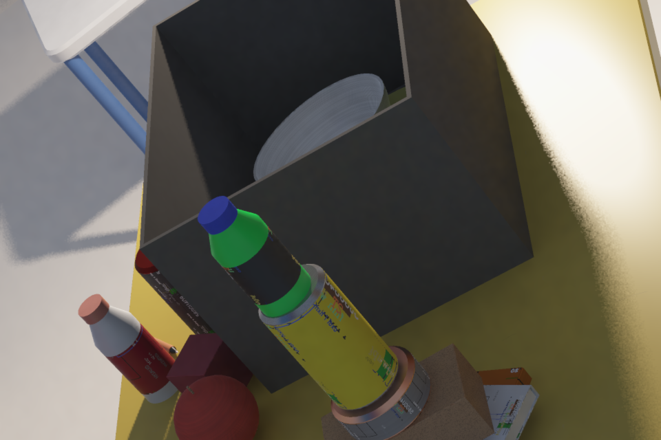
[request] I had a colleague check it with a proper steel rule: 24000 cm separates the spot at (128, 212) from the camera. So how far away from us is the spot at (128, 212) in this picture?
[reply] 24000 cm can't be right. It looks like about 396 cm.
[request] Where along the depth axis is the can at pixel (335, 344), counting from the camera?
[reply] 171 cm
